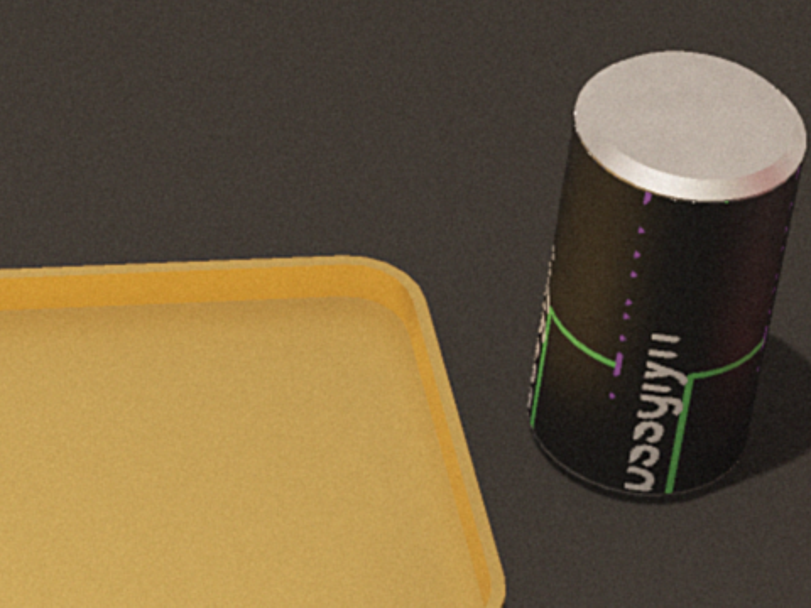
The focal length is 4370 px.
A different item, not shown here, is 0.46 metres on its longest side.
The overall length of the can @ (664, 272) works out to 0.13 metres.
